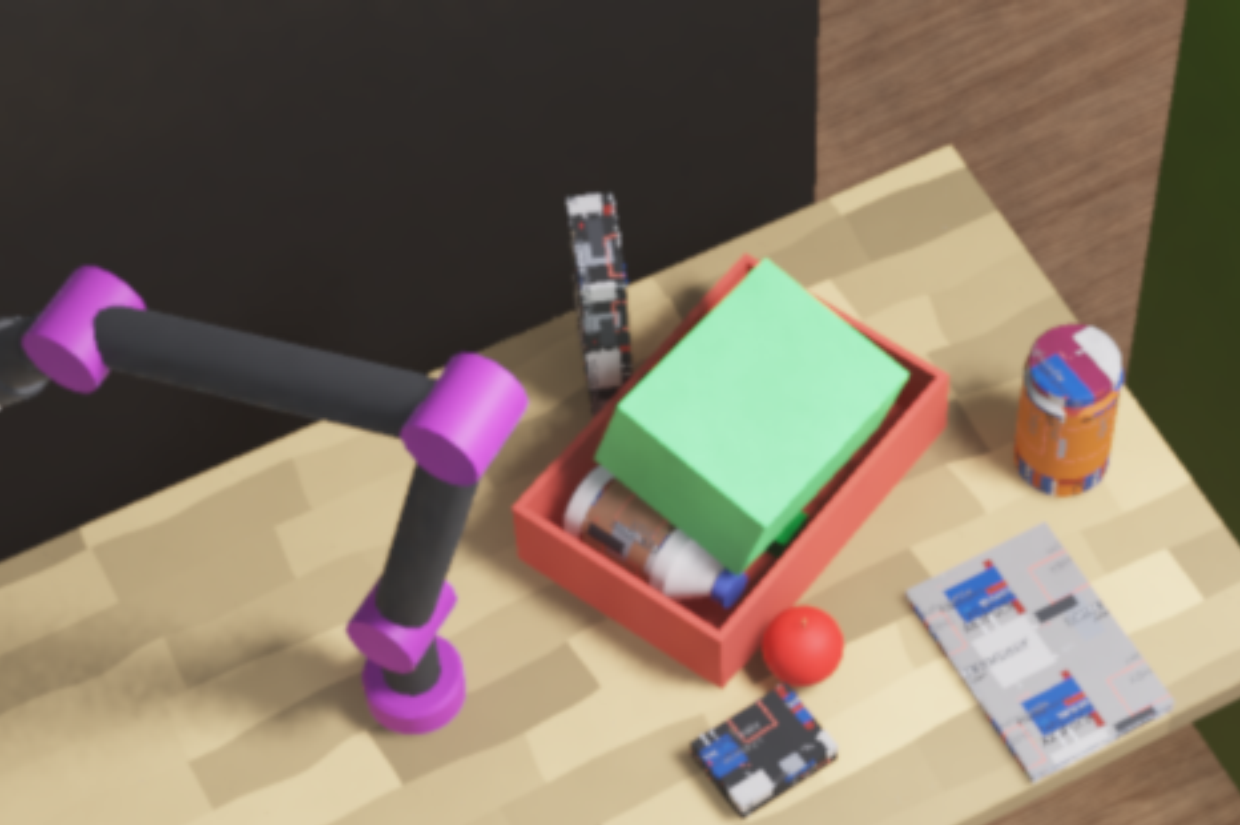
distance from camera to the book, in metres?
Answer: 2.61
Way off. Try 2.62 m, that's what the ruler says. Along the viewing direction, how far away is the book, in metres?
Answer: 2.62
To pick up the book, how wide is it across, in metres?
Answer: 0.13
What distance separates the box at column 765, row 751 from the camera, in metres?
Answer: 2.56
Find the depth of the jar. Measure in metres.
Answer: 2.59
